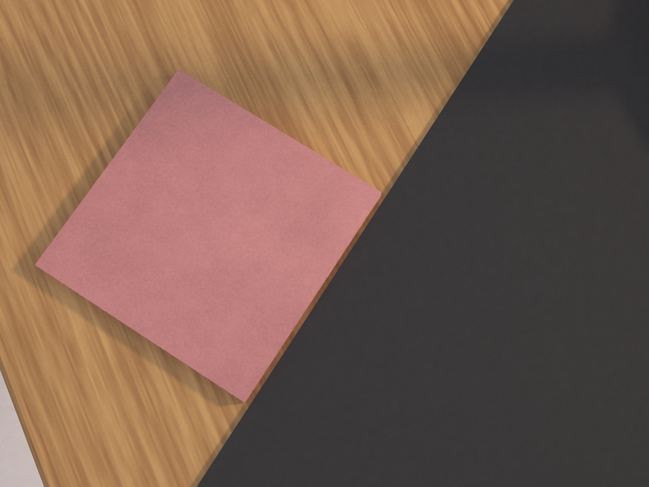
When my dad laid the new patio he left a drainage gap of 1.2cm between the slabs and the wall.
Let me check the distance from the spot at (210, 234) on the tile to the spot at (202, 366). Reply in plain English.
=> Around 4.2cm.
